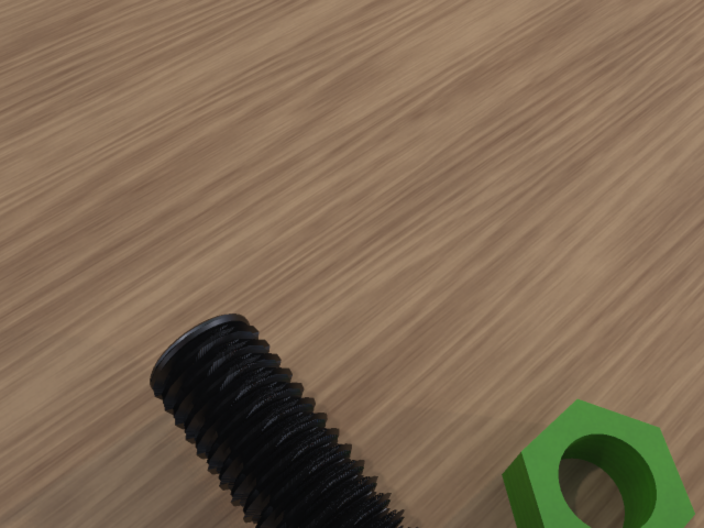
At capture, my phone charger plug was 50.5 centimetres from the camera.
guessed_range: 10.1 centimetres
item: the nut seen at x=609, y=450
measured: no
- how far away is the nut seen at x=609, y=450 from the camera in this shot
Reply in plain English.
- 12.8 centimetres or so.
